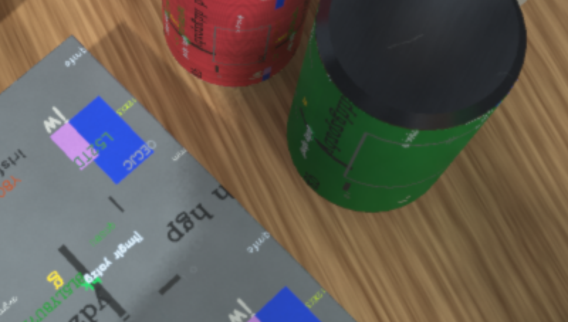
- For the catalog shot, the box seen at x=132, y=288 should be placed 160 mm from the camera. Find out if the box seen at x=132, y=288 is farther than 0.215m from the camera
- Yes
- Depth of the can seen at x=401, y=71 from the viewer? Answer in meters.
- The camera sees the can seen at x=401, y=71 at a depth of 0.324m.
